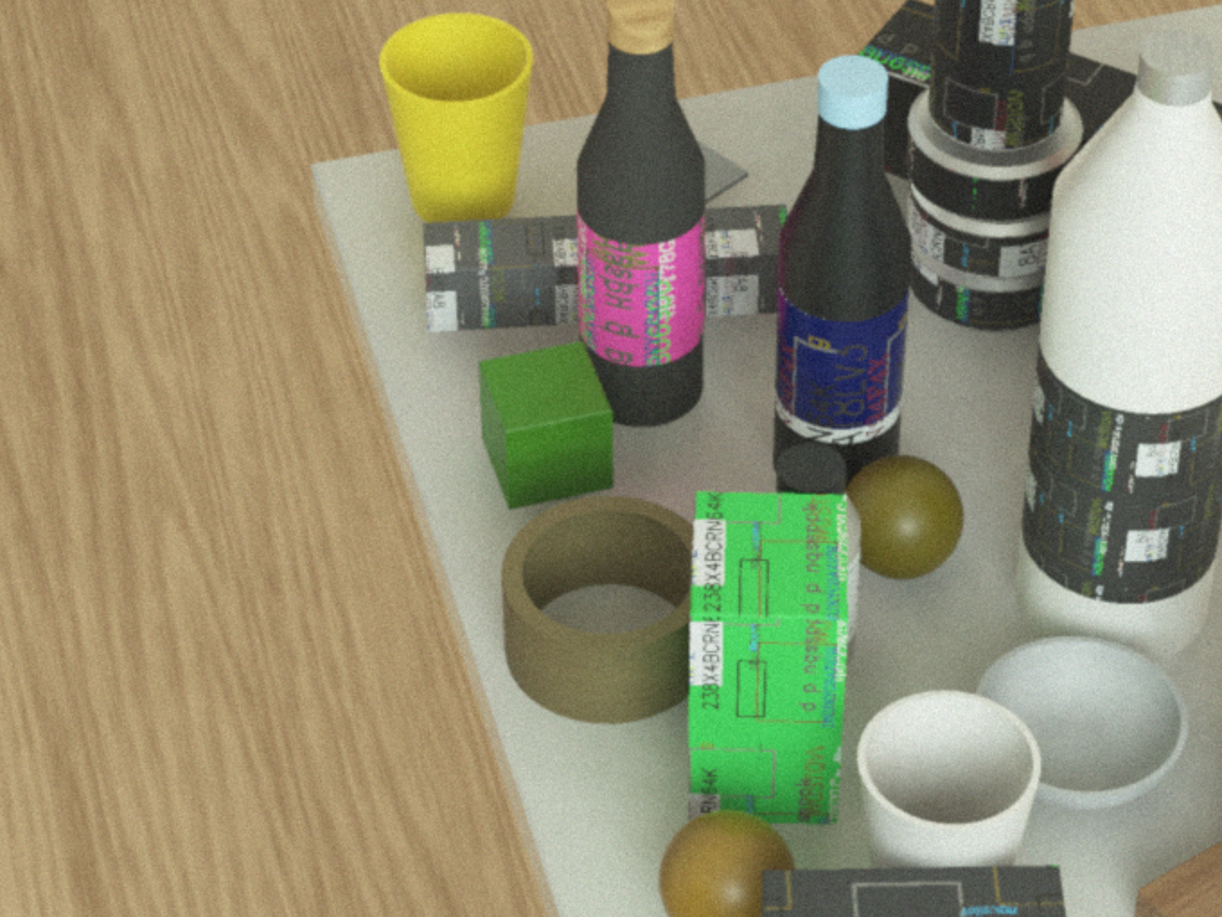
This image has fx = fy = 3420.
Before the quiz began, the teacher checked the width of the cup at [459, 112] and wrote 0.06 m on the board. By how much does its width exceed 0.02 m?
It works out to 0.04 m.

